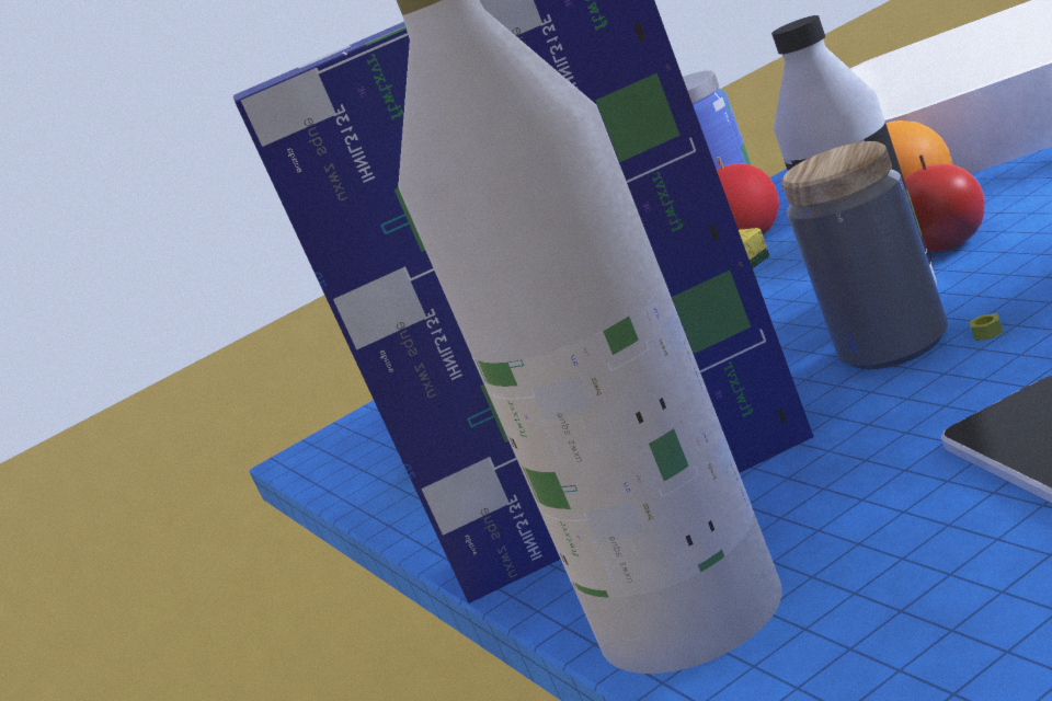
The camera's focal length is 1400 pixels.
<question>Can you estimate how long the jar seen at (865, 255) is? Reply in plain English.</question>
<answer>I make the jar seen at (865, 255) about 129 mm.</answer>
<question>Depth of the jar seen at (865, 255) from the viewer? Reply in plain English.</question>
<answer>Roughly 778 mm.</answer>
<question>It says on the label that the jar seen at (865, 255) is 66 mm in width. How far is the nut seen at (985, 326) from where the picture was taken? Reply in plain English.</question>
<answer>802 mm from the camera.</answer>
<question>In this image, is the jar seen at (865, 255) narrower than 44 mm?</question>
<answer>No.</answer>
